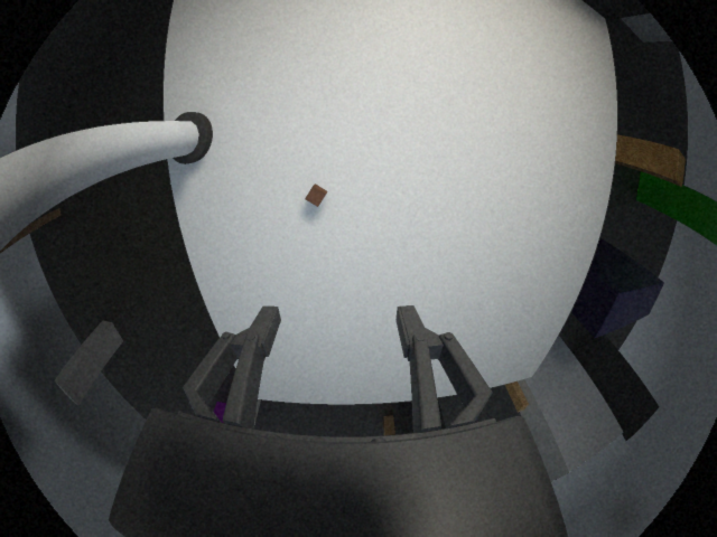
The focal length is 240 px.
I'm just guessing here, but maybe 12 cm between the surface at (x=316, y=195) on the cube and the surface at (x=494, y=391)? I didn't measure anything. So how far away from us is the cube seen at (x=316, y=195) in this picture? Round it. 34 cm
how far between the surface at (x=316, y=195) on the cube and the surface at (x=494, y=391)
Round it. 272 cm
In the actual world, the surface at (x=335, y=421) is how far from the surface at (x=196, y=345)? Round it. 159 cm
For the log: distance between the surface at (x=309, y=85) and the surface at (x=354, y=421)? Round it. 270 cm
